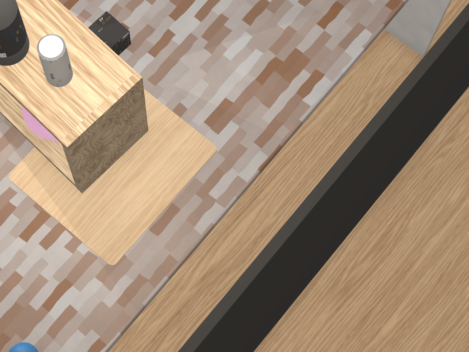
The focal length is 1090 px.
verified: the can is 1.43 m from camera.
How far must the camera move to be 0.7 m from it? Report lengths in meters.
That comes to 0.73 m.
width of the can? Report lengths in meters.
For the can, the width is 0.04 m.
